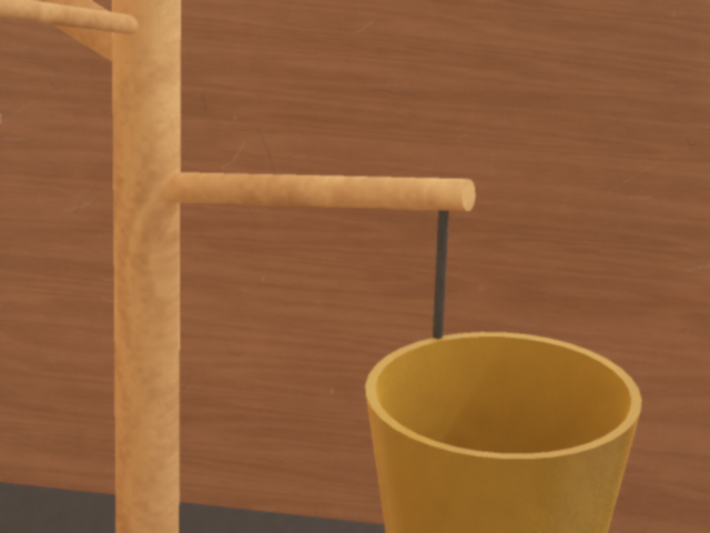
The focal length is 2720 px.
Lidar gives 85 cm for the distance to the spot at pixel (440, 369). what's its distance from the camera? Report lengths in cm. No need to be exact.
85 cm

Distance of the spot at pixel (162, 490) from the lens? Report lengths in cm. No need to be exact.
91 cm

